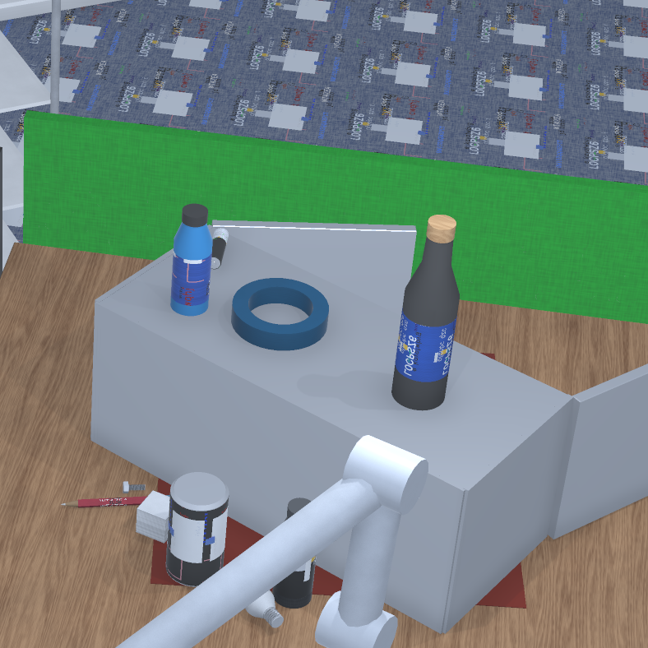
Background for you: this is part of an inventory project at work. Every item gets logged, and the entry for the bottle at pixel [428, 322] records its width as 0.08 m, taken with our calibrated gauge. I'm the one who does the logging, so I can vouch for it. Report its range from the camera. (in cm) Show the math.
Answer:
True size ≈ 8.0 cm (given)
Edges: (402, 308), (456, 316)
Size in pixels = √((456 − 402)² + (316 − 308)²) = 55 px
Focal length ≈ 2220 px
Depth = focal length × true size ÷ size in pixels = 2220 × 8.0 ÷ 55 = 322.9 cm
